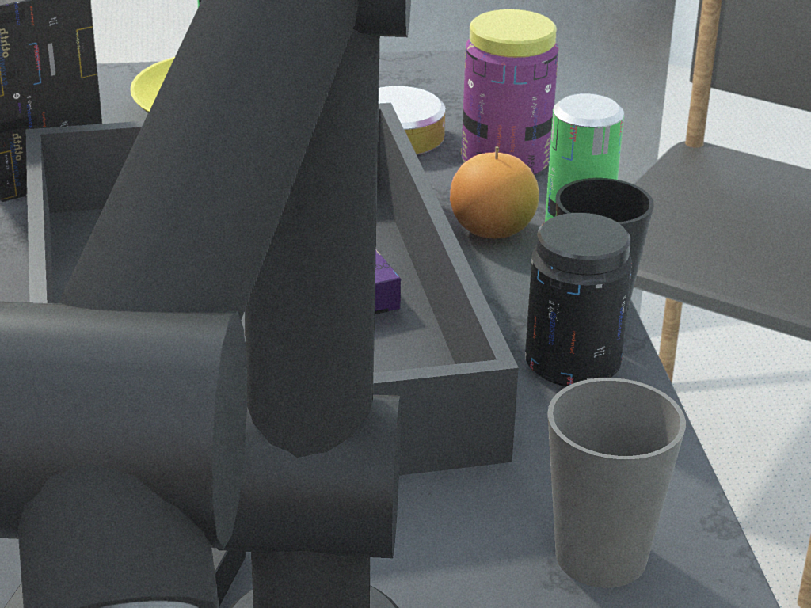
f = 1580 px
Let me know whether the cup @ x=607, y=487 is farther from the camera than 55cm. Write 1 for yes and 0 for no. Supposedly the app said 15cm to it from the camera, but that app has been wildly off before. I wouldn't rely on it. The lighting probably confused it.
1

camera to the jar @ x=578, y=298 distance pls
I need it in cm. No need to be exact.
106cm

